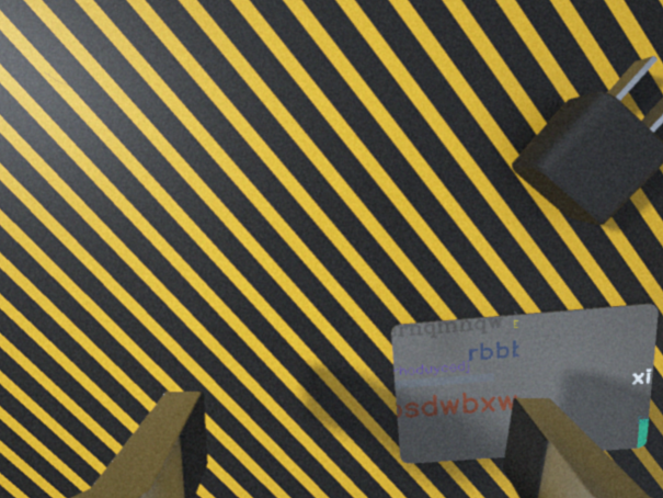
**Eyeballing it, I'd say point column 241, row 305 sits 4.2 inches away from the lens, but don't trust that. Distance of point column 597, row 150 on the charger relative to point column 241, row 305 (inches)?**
4.4

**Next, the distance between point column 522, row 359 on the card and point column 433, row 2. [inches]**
4.5

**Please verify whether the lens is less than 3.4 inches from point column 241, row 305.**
no

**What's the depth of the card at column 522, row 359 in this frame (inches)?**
5.2

